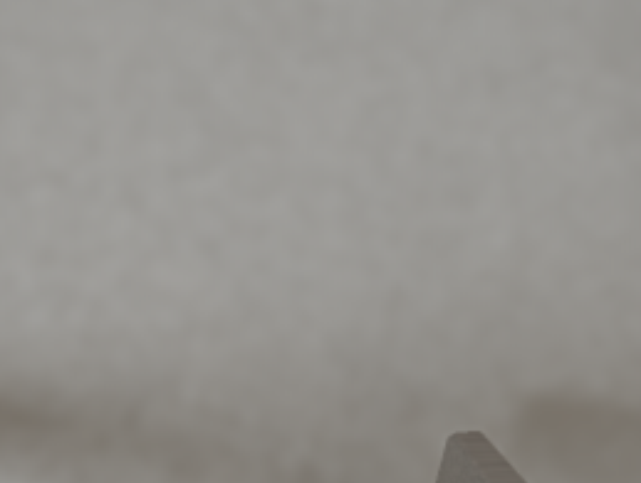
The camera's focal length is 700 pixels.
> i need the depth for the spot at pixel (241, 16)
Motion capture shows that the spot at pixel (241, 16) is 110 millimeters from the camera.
110 millimeters.
